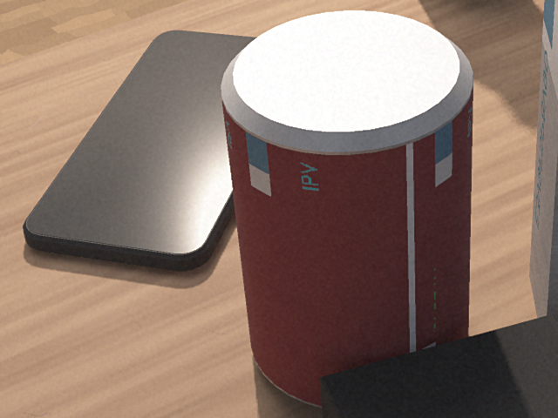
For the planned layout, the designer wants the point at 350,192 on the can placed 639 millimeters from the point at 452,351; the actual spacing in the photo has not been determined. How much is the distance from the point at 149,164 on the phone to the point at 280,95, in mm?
163 millimeters
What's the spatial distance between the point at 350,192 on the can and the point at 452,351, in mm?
69 millimeters
